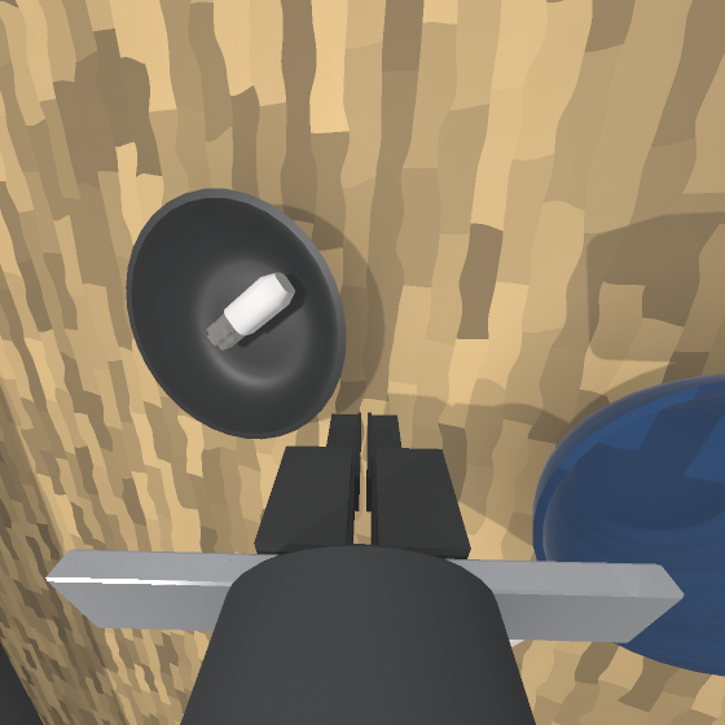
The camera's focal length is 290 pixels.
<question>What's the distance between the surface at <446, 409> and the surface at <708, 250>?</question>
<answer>about 4 inches</answer>
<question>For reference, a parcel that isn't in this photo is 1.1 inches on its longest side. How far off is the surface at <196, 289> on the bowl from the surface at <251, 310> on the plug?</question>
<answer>about 1.6 inches</answer>
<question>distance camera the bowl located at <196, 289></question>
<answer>about 5.4 inches</answer>
